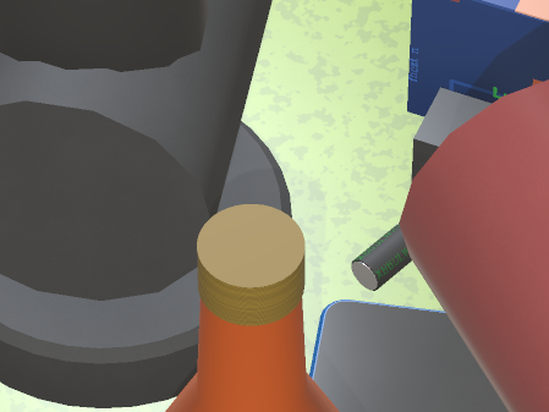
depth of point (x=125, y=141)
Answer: 4.1 feet, roughly.
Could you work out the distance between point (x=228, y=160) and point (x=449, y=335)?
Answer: ~0.4 feet
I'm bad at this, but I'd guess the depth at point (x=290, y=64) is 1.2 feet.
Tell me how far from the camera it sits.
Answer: Estimated at 4.8 feet.
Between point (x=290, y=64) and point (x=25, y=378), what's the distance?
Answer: Roughly 0.6 feet in a straight line.
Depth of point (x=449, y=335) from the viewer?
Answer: Estimated at 4.5 feet.
